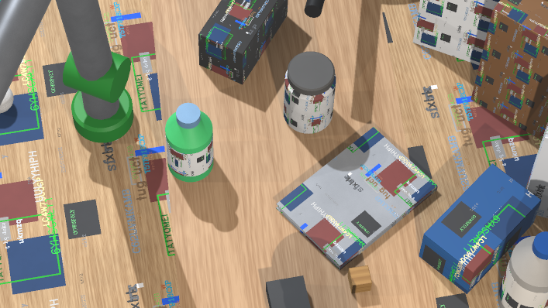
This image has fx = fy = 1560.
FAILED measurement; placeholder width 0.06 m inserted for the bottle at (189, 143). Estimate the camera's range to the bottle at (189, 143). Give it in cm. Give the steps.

True size ~ 5.8 cm
Edge pixels: (166, 143), (212, 141)
Size in the image = sqrt((212 - 166)**2 + (143 - 141)**2) = 46 px
Depth = focal length * true size / size in the image = 1560 * 5.8 / 46 = 196.7 cm
